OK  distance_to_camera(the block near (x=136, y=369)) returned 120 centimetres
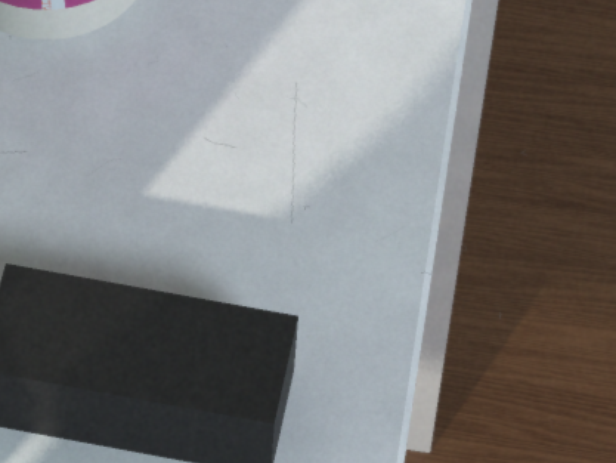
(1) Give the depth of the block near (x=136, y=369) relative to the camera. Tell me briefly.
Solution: The range from the camera to the block near (x=136, y=369) is 120 centimetres.
